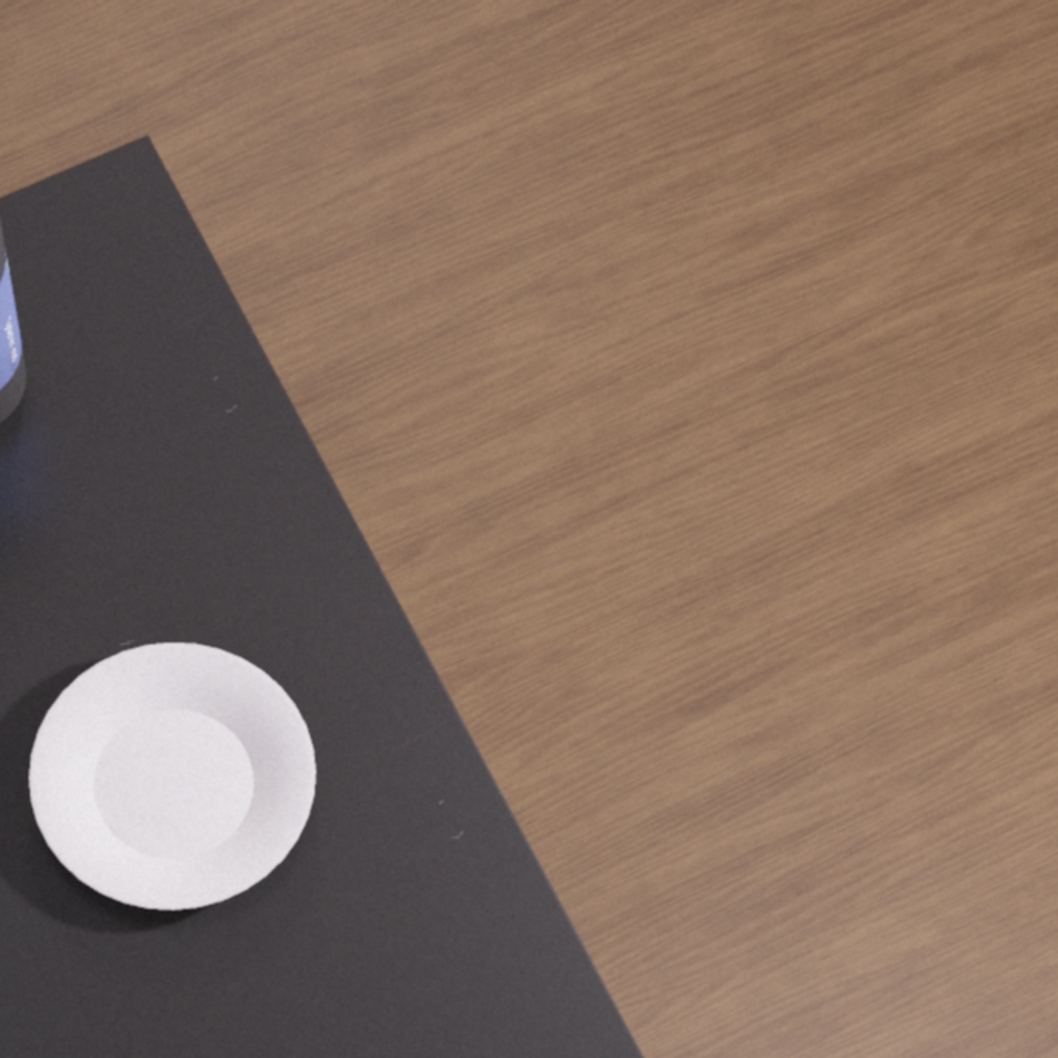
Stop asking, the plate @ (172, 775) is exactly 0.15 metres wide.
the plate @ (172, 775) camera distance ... 2.16 metres
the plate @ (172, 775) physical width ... 0.15 metres
